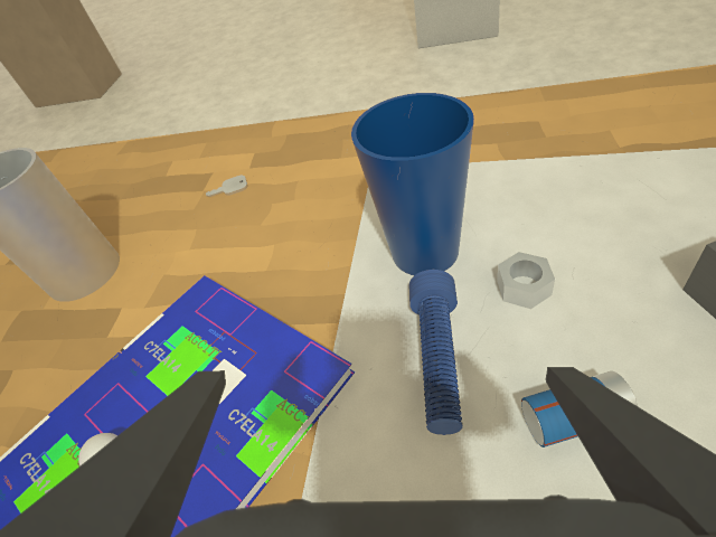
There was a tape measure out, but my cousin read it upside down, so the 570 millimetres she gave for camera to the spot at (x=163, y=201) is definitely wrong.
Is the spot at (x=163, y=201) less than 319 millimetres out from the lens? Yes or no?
No
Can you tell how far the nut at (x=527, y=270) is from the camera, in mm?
That's 316 millimetres.
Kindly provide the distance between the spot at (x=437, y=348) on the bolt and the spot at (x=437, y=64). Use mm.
Around 1865 millimetres.
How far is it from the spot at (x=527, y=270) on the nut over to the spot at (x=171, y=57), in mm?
My estimate is 2731 millimetres.
